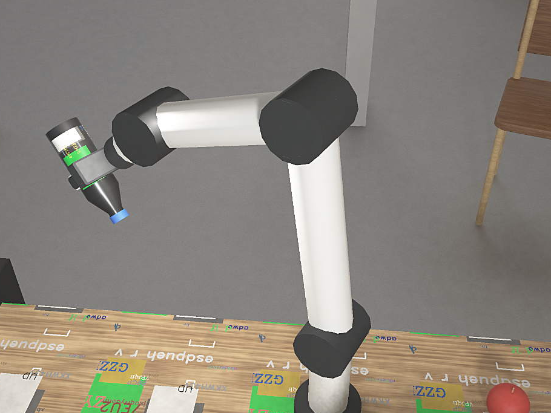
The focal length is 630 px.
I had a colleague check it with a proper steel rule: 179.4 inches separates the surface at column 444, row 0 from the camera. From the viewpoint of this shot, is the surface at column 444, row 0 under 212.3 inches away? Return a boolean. true
